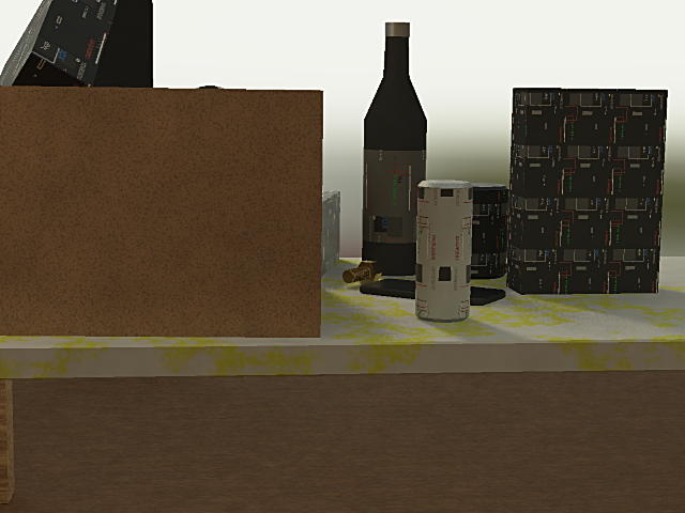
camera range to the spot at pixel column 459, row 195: 45.7in
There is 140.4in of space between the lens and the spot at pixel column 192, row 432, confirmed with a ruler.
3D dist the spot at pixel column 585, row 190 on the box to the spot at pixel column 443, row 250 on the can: 9.6in
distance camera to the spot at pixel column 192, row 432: 140.4in
